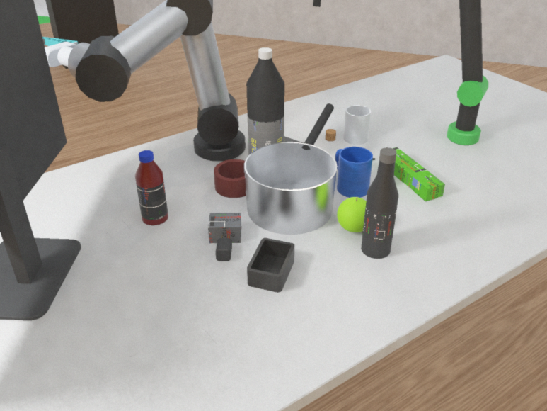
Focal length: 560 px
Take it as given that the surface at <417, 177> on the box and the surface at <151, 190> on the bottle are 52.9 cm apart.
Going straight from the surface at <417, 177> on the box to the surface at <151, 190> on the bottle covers 52.9 cm.
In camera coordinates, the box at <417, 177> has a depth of 112.6 cm.
